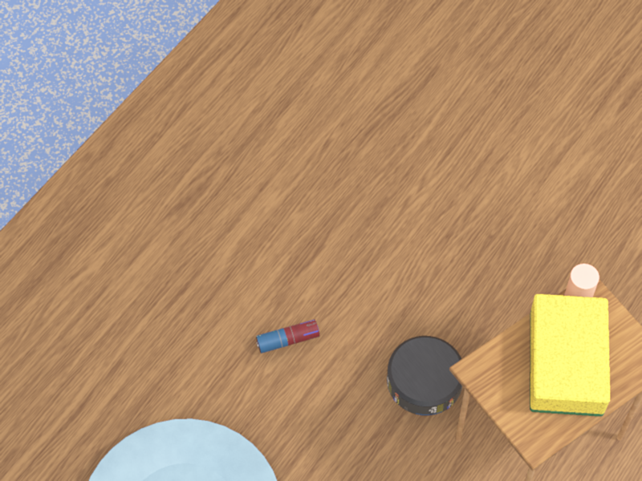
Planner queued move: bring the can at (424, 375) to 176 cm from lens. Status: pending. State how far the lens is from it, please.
Depth: 157 cm.
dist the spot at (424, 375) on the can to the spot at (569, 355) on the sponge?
Close to 25 cm.
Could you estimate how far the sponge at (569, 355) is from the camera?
Looks like 135 cm.
